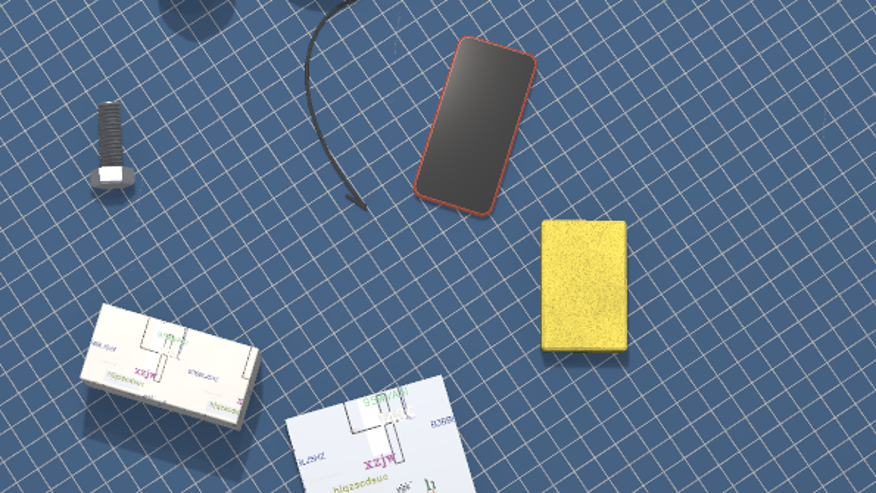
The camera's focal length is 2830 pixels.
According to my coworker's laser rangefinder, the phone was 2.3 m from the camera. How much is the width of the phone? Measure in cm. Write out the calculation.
Distance from the camera = 230.0 cm (as stated)
Endpoints: (436, 114), (513, 138)
Size in the image = √((513 - 436)² + (138 - 114)²) = 81 px
True size = distance from the camera × size in the image / focal length = 230.0 × 81 / 2830 = 6.6 cm
